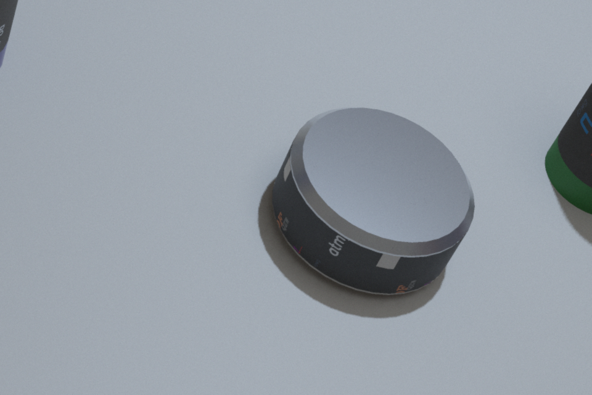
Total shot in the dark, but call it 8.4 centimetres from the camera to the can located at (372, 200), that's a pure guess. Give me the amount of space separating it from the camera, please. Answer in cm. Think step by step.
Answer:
True size ≈ 8.3 cm
Edge pixels: (286, 155), (458, 246)
Size in the image = √((458 − 286)² + (246 − 155)²) = 195 px
Focal length ≈ 1470 px
Depth = focal length × true size ÷ size in the image = 1470 × 8.3 ÷ 195 = 62.6 cm
